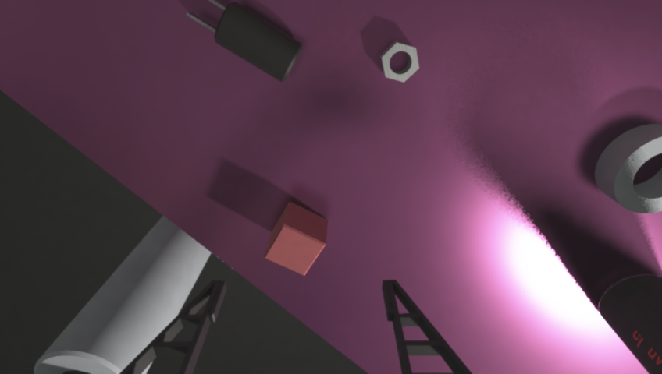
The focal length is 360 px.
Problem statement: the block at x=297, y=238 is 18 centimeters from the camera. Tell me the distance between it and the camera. That's 18 centimeters.
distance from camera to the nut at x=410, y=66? The camera is 15.7 centimeters from the nut at x=410, y=66.
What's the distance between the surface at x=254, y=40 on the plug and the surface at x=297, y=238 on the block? Straight line: 9.4 centimeters.
